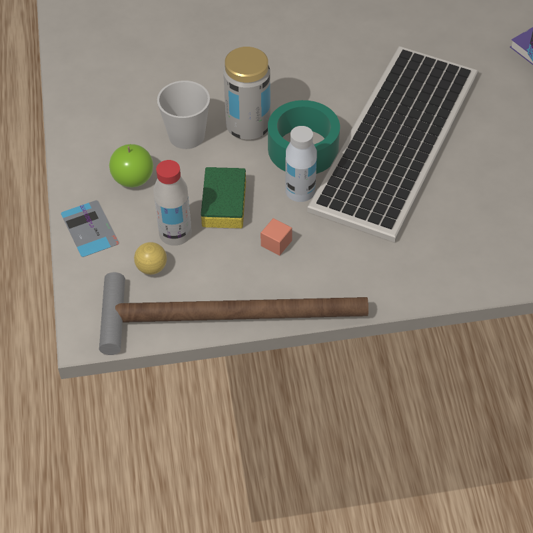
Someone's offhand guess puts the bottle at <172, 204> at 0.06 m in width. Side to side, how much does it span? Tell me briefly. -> roughly 0.04 m
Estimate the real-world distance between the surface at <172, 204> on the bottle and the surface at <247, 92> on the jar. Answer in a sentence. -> The distance is about 0.21 m.
